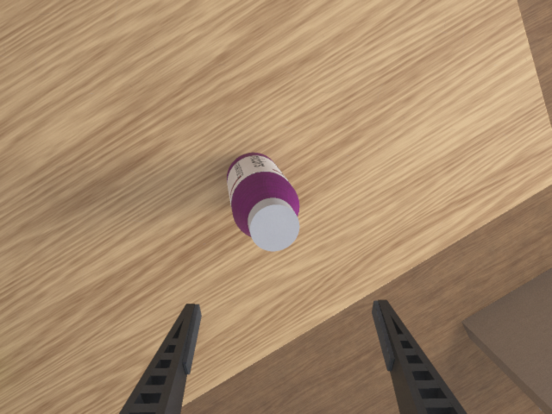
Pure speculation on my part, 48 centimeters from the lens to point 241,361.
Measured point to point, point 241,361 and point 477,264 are 135.2 centimeters apart.
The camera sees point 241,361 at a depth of 39.9 centimeters.
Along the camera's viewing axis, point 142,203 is 32.7 centimeters out.
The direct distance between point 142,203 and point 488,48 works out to 33.2 centimeters.
